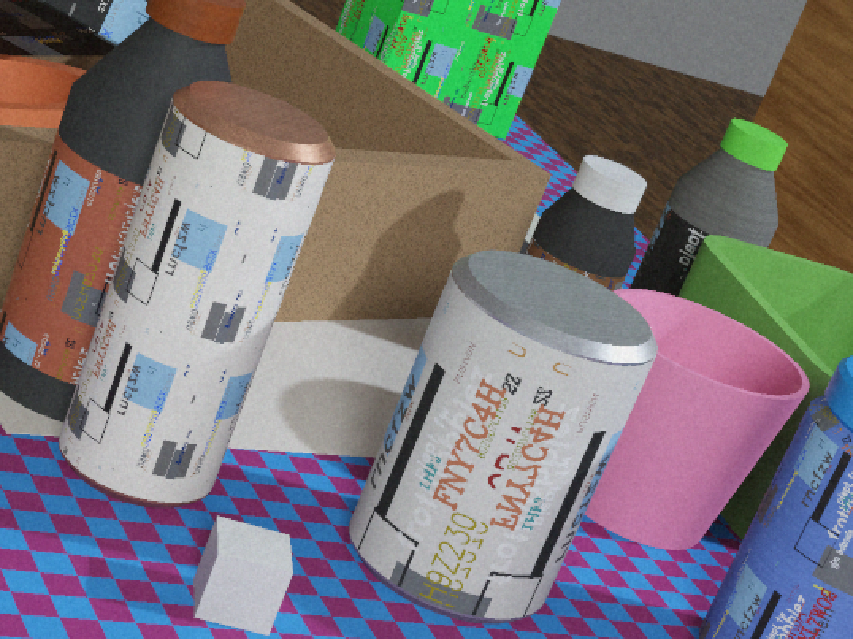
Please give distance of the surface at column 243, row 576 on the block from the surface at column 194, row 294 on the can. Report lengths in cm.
9.1 centimetres
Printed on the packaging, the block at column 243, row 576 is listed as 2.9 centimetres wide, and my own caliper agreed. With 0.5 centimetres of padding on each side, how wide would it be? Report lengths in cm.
3.9 centimetres
